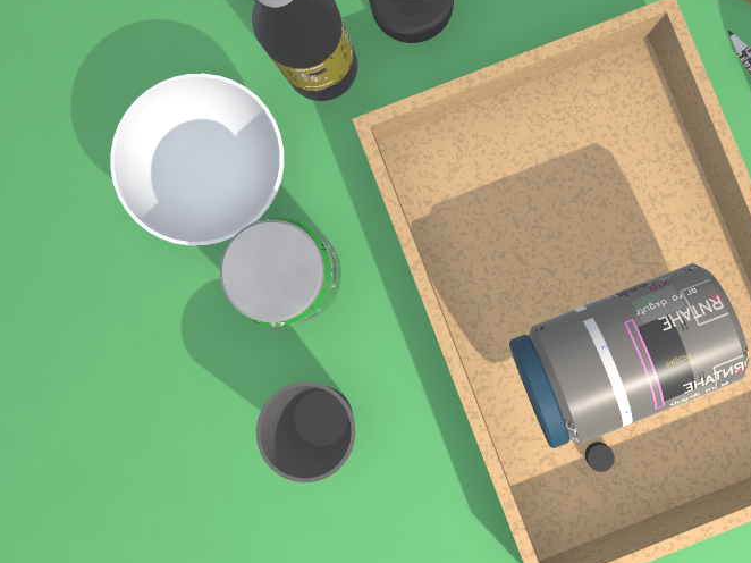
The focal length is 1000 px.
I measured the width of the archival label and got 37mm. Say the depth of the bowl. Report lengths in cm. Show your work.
True span ≈ 13.2 cm
Edge pixels: (110, 159), (283, 159)
Apparent span = 283 - 110 = 173 px
Distance from the camera = focal length × true span / apparent span = 1000 × 13.2 / 173 = 76.3 cm
